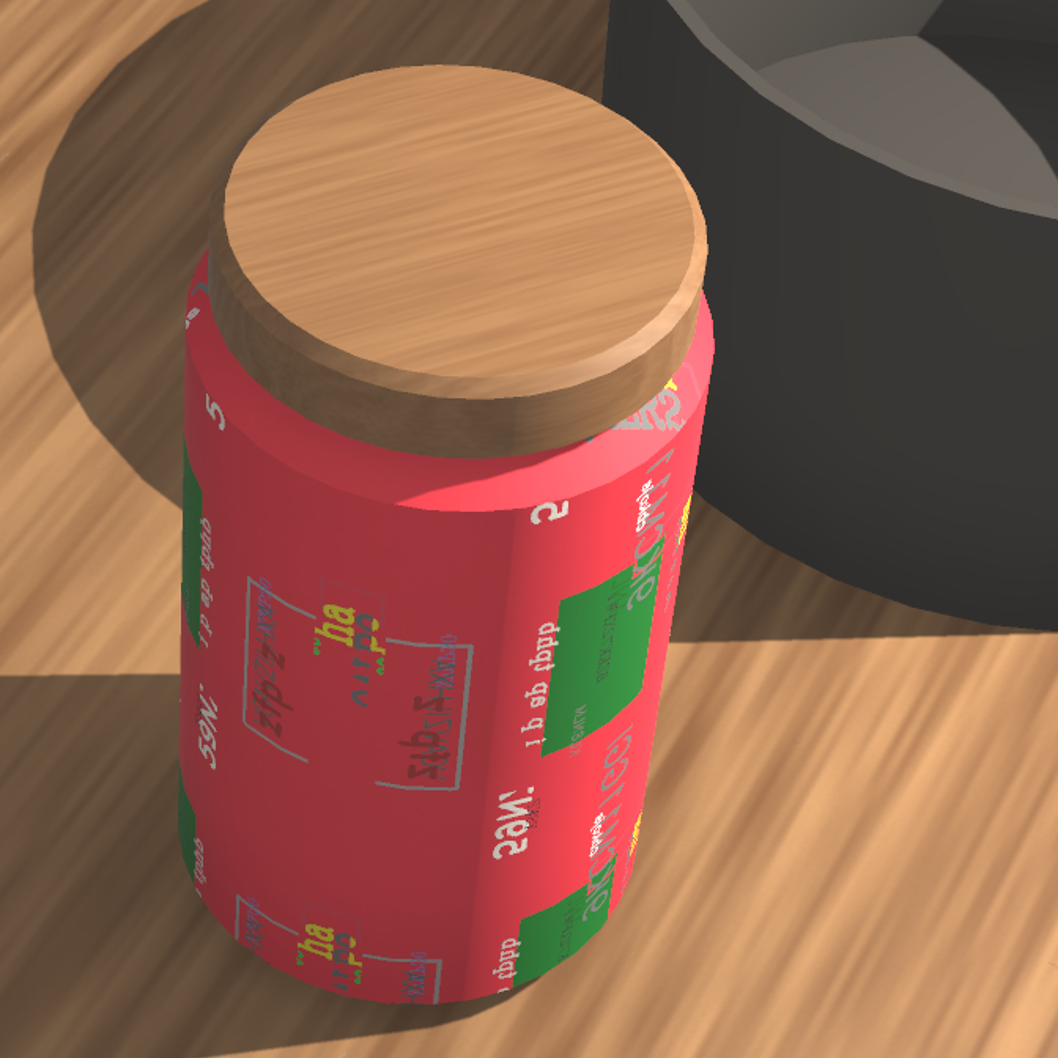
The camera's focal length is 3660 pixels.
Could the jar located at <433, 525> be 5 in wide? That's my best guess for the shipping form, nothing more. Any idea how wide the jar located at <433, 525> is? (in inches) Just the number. 2.8
